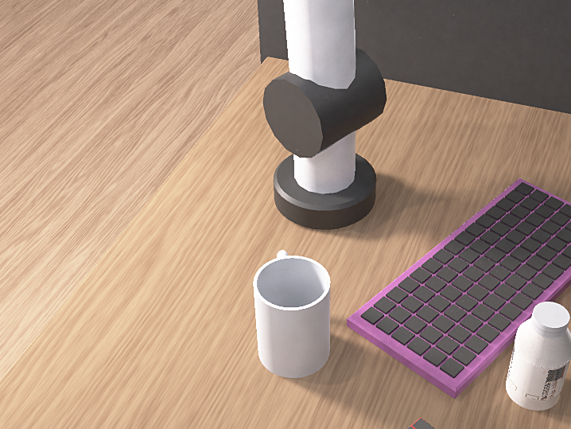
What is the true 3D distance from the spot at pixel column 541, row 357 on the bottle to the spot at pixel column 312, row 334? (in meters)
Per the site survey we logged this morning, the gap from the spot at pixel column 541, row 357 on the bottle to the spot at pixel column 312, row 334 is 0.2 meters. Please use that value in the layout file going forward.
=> 0.2 meters
